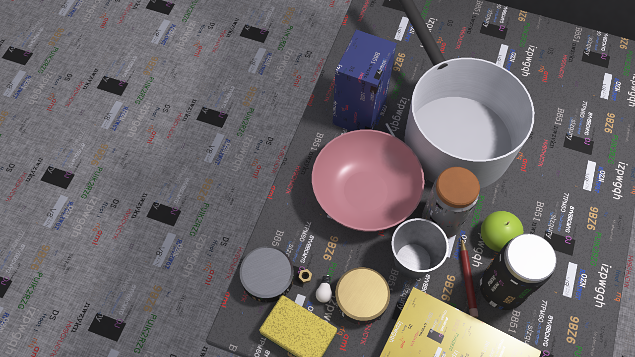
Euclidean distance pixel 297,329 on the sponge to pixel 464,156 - 42.6 centimeters
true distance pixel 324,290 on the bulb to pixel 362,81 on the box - 33.4 centimeters
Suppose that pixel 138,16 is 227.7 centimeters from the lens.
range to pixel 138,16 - 227.7 centimeters
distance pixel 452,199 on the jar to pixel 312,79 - 129.3 centimeters
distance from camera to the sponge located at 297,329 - 96.8 centimeters
